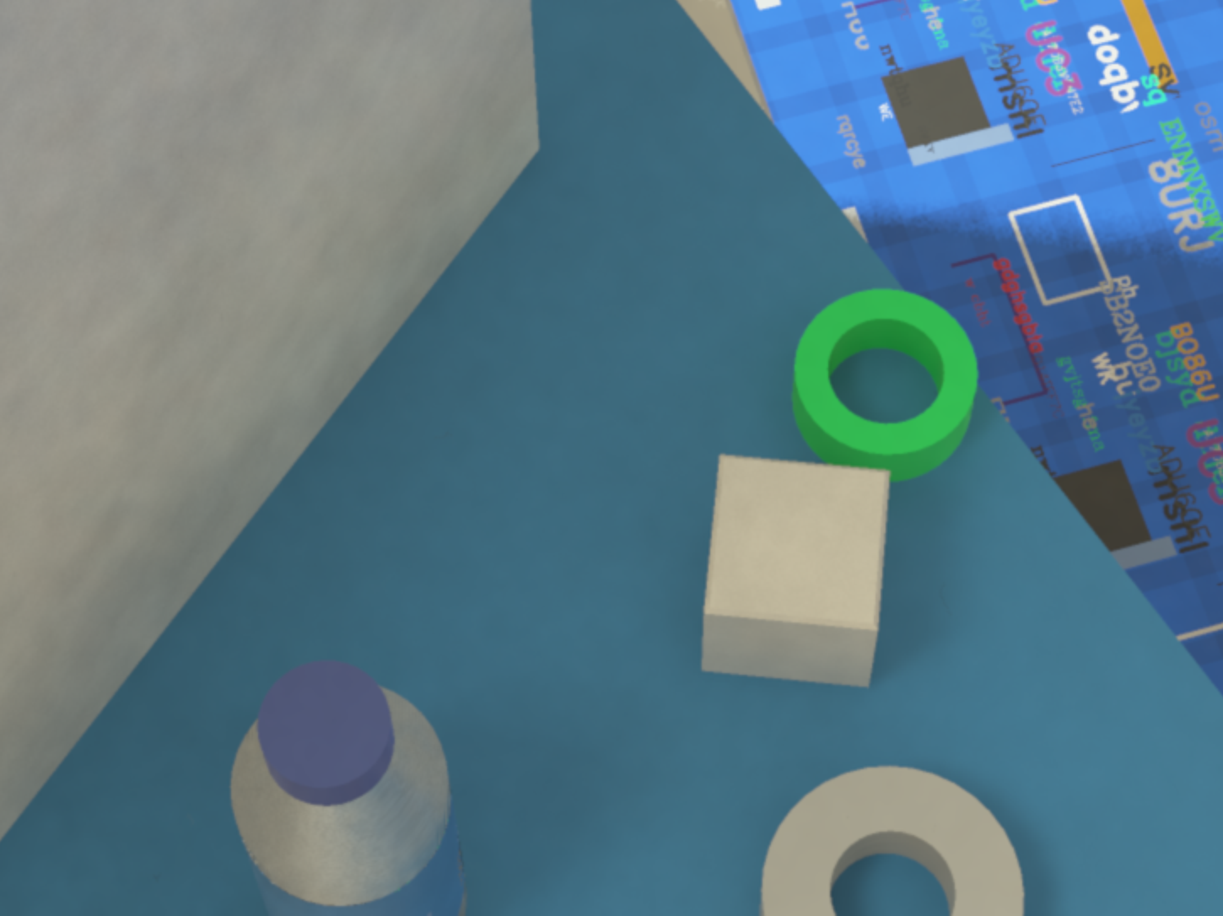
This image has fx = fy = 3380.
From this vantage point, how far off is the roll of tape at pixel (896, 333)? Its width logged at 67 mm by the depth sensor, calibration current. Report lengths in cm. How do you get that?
True size = 6.7 cm, as given
Opposite edges: (796, 358), (970, 407)
Apparent size = √((970 − 796)² + (407 − 358)²) = 181 px
Depth = focal length × true size ÷ apparent size = 3380 × 6.7 ÷ 181 = 125.1 cm
